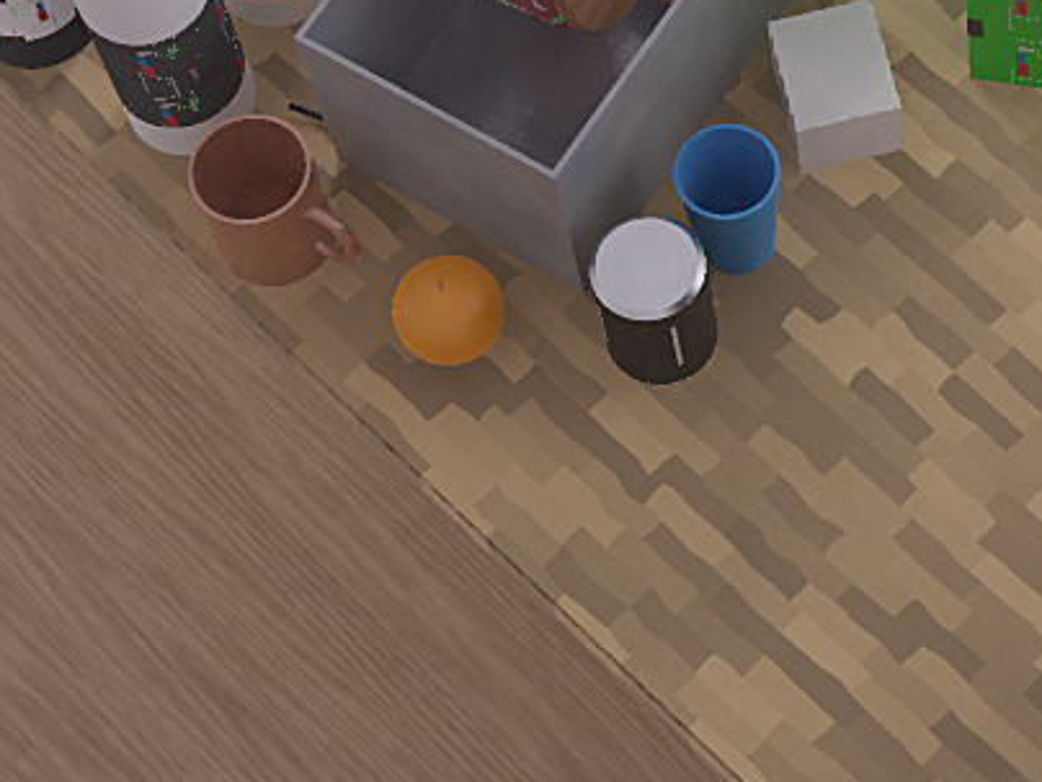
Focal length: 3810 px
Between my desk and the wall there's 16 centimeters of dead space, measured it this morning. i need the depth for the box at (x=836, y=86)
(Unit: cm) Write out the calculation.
Physical size ≈ 7.2 cm
Edges: (783, 98), (889, 72)
Size in the image = sqrt((889 - 783)^2 + (98 - 72)^2) = 109 px
Depth = focal length * physical size / size in the image = 3810 * 7.2 / 109 = 251.7 cm
